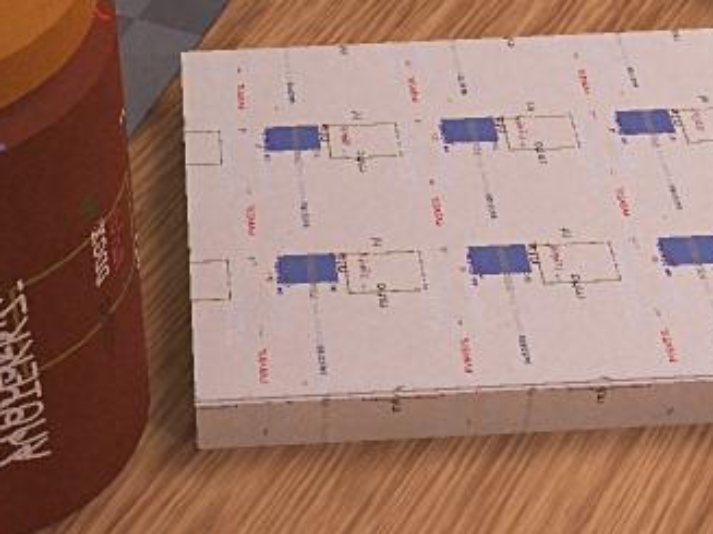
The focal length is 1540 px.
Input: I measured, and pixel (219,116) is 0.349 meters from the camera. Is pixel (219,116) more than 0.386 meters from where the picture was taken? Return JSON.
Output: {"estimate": false}
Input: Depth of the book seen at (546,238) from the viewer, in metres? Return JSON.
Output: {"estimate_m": 0.327}
